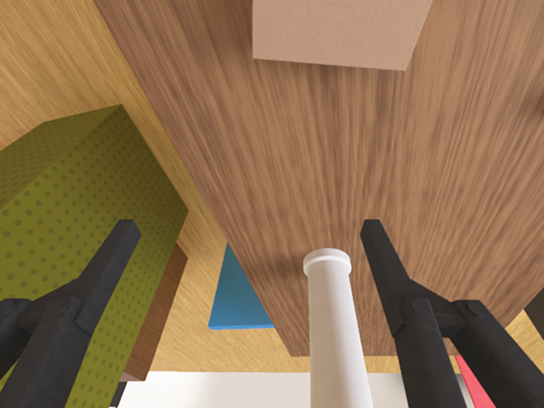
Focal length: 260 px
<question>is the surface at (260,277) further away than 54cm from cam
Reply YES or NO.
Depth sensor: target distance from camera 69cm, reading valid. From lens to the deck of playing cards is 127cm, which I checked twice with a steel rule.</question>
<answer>YES</answer>
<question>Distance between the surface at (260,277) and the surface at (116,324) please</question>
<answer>85.3cm</answer>
